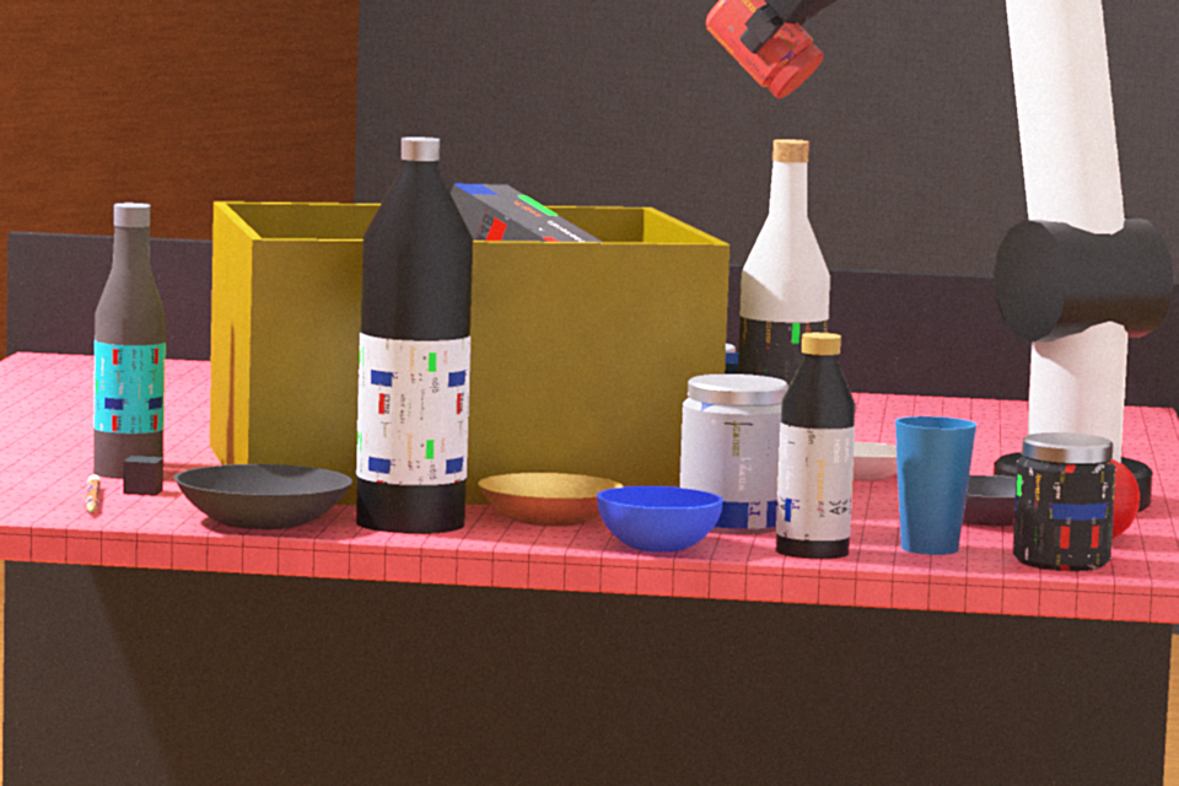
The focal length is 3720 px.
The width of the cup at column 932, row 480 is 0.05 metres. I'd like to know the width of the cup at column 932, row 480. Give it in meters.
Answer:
0.05 metres
